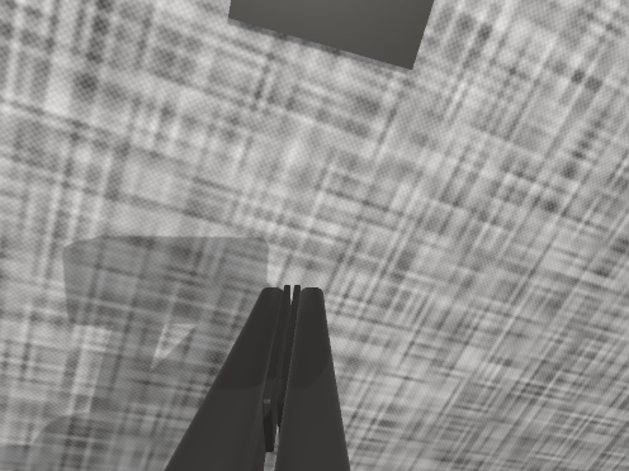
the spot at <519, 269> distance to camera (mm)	244
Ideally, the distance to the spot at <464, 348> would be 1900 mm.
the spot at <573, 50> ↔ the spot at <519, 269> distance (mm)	115
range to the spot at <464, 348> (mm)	266
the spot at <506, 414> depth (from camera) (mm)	297
